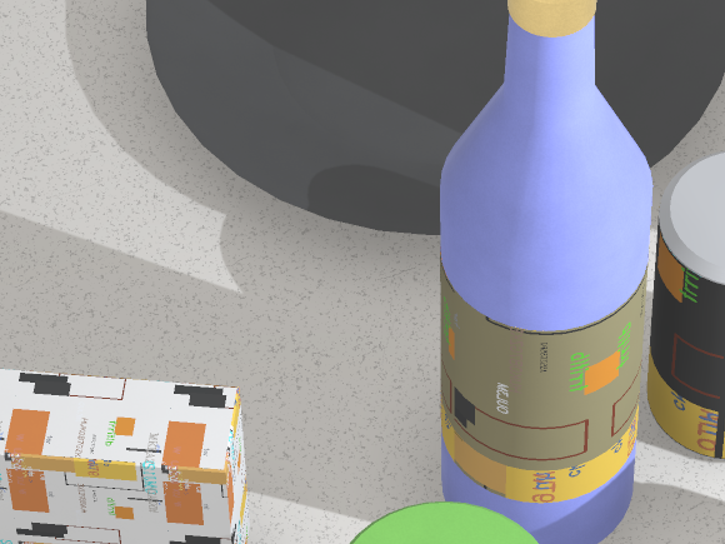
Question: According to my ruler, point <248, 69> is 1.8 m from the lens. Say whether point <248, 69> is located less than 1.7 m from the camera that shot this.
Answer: Nope.

